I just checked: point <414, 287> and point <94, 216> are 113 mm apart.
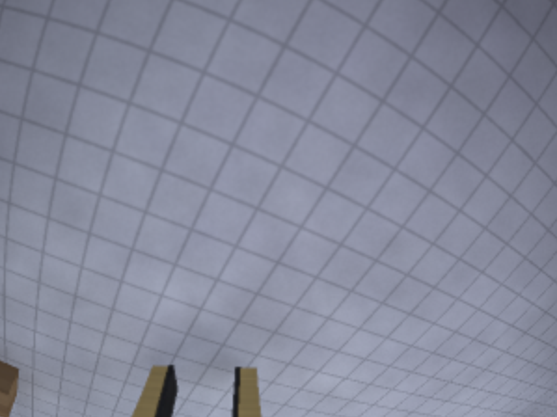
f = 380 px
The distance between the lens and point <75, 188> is 103 mm.
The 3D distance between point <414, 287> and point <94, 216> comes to 113 mm.
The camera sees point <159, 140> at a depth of 99 mm.
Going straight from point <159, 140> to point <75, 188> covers 31 mm.
